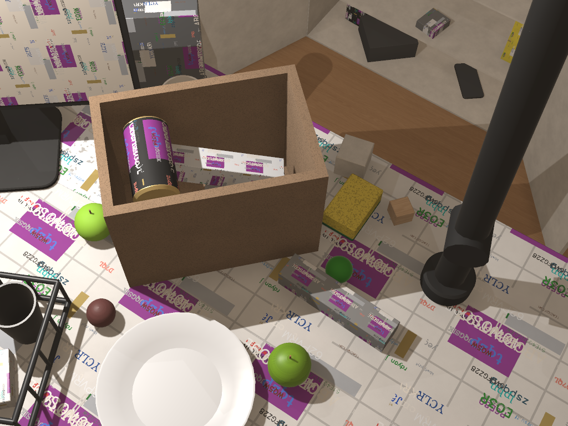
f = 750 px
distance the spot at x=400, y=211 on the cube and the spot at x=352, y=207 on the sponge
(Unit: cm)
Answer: Approx. 7.8 centimeters
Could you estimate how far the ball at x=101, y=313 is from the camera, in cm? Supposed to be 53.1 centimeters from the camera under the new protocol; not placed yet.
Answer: Approx. 109 centimeters
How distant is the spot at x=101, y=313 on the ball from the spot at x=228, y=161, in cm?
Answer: Approx. 29.4 centimeters
